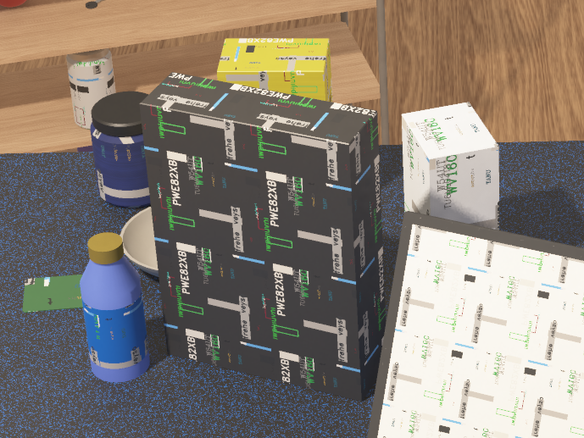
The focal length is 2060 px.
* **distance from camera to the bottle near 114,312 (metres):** 1.79
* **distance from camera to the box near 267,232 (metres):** 1.73
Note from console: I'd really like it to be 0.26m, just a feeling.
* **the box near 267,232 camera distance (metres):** 1.73
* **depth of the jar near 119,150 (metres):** 2.03
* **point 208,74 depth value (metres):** 3.39
